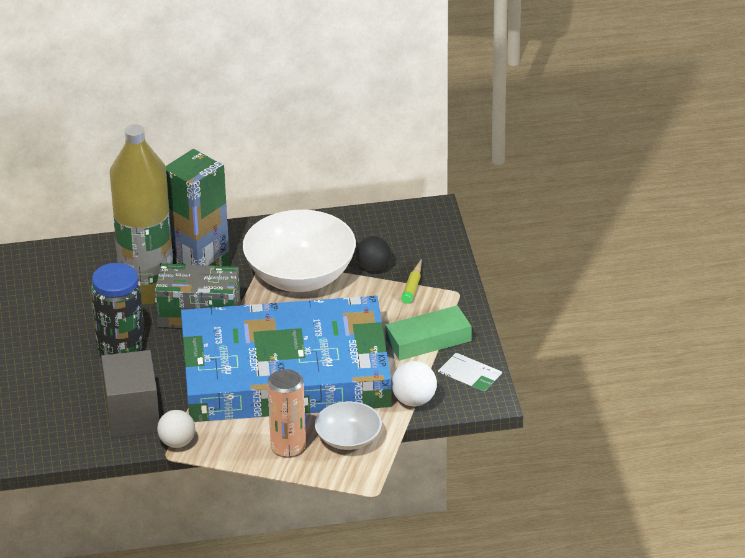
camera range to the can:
4.24 meters.
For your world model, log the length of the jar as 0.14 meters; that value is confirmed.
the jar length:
0.14 meters.
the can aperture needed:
0.05 meters.
